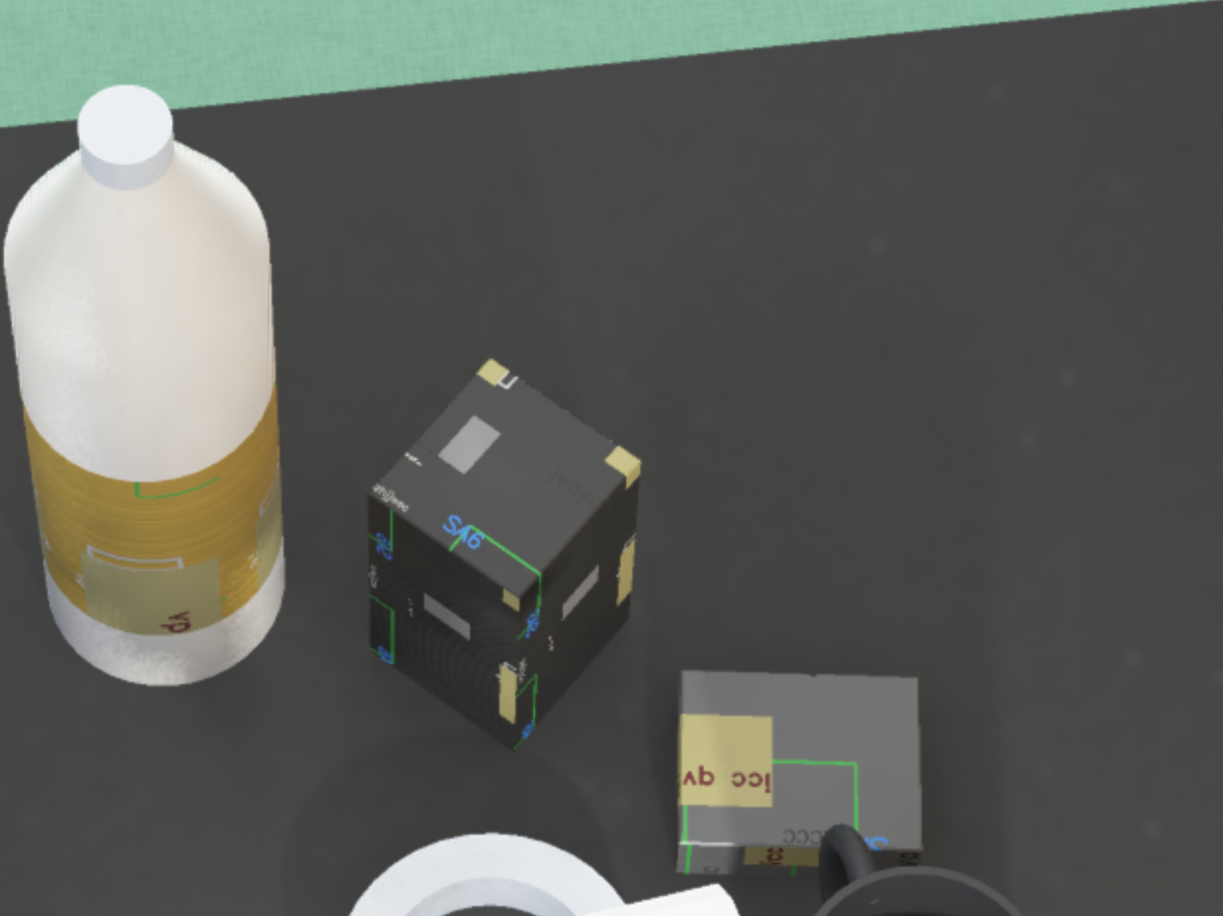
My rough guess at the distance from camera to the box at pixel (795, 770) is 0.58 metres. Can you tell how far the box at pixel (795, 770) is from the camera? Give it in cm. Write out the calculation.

Real size ~ 8.6 cm
Opposite edges: (678, 773), (920, 773)
Size in the image = 920 - 678 = 242 px
Focal length ~ 5170 px
Distance from the camera = focal length * real size / size in the image = 5170 * 8.6 / 242 = 183.7 cm
